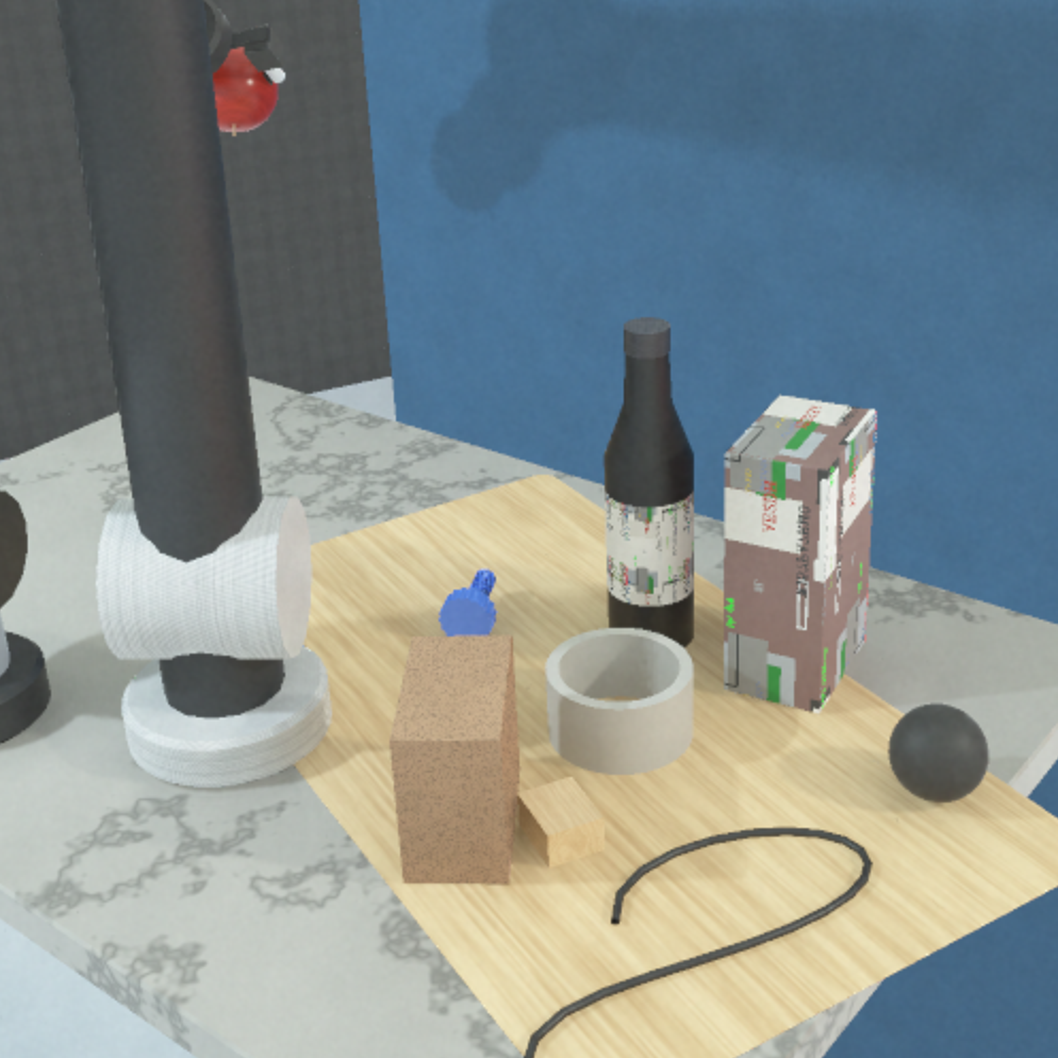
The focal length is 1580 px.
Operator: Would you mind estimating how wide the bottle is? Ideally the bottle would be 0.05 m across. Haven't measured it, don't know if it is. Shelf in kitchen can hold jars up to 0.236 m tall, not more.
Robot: I'd estimate 0.057 m.
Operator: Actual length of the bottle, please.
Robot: Approximately 0.216 m.
